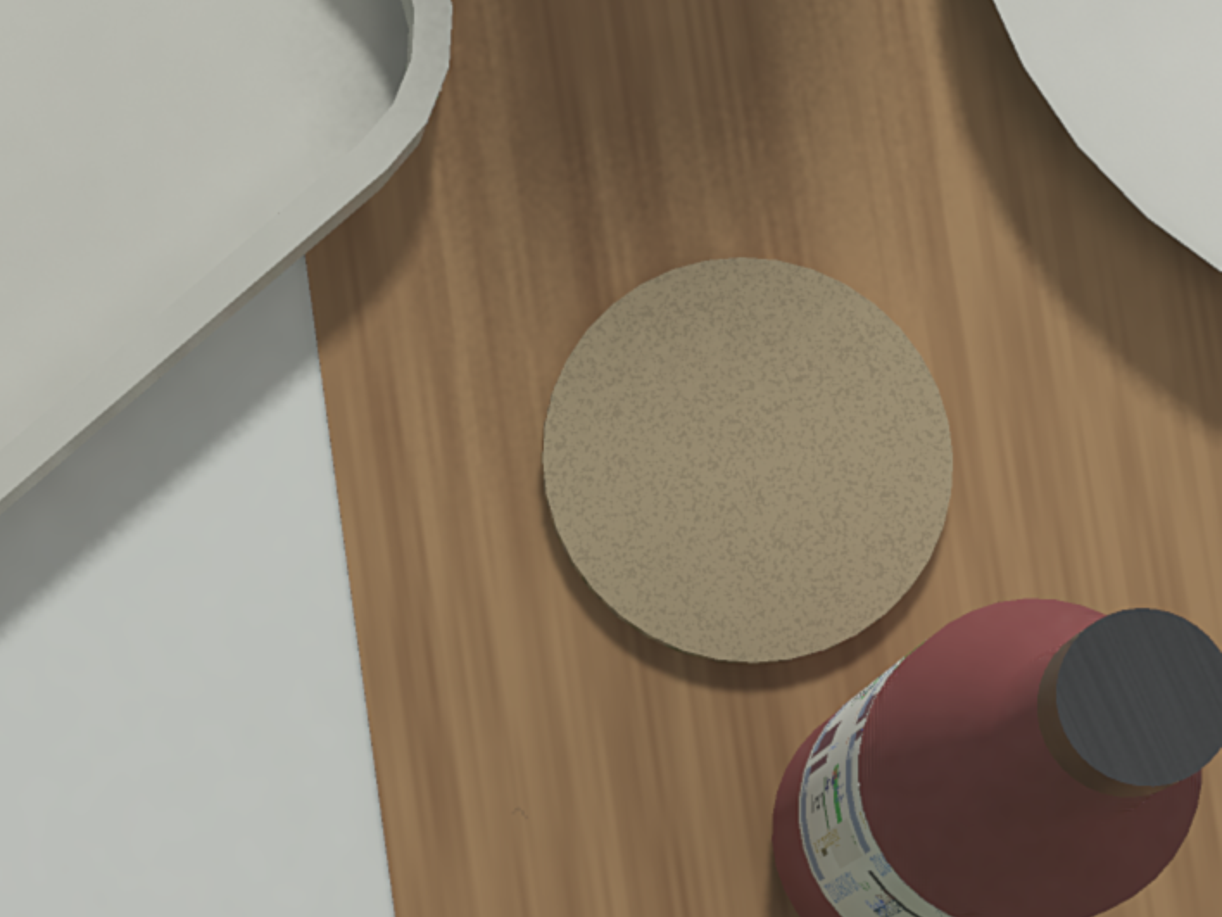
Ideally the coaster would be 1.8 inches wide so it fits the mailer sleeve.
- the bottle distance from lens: 37.5 inches
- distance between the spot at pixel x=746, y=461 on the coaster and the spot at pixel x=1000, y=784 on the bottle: 7.6 inches
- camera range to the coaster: 44.7 inches
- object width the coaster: 3.4 inches
